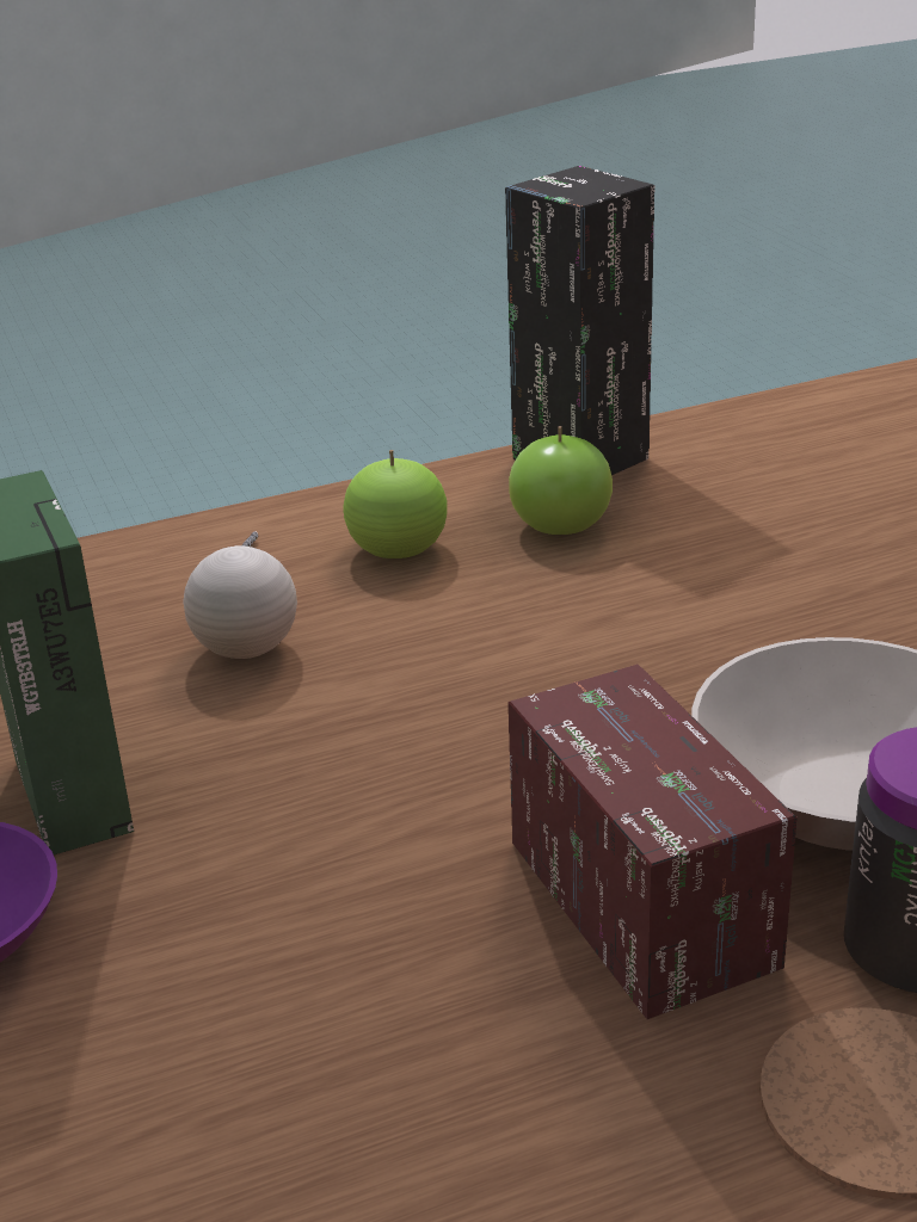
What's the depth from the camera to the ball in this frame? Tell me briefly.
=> 88 cm.
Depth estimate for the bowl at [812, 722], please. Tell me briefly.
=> Around 82 cm.
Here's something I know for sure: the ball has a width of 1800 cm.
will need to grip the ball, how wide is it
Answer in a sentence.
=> Roughly 6.4 cm. The 1800 cm figure must have the wrong number or unit.
